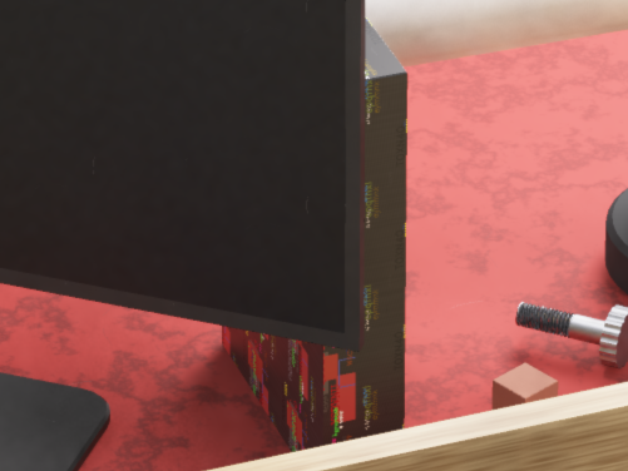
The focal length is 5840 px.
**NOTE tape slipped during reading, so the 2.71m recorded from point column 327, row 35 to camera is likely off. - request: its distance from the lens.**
3.28m

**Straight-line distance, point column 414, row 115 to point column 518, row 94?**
0.08m

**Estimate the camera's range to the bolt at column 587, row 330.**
3.61m

